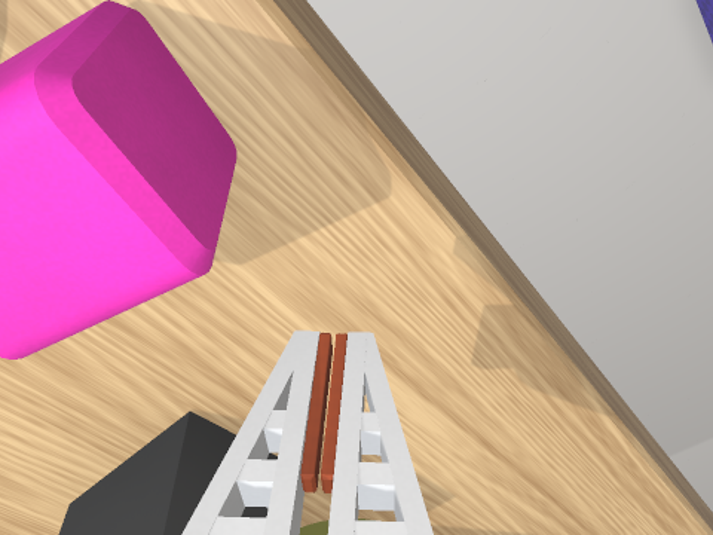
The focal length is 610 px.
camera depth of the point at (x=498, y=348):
169 mm.
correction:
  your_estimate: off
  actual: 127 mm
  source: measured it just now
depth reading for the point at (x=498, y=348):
127 mm.
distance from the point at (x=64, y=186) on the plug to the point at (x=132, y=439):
93 mm.
